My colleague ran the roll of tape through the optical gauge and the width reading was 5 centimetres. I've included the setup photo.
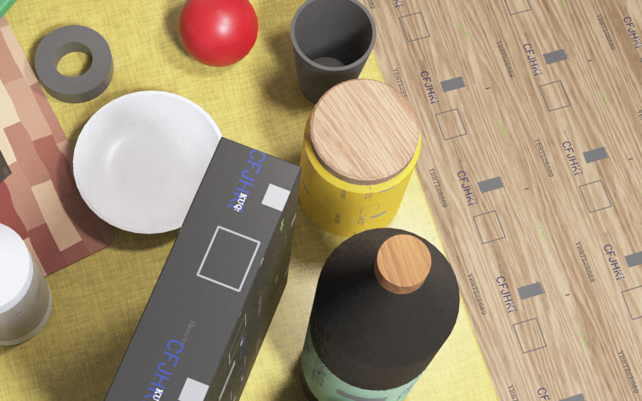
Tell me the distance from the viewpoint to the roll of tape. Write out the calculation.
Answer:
Real span = 5.0 cm (as stated)
Opposite edges: (38, 76), (110, 52)
Span in pixels = √((110 - 38)² + (76 - 52)²) = 76 px
Focal length ≈ 1240 px
Distance from the camera = focal length · real span / span in pixels = 1240 · 5.0 / 76 = 81.6 cm
